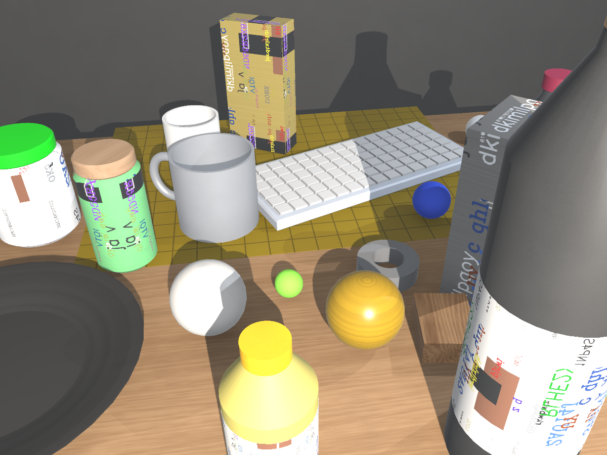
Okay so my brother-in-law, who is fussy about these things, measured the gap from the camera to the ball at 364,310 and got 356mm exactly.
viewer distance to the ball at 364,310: 356mm
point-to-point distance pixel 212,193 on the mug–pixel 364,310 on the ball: 176mm
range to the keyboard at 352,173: 562mm
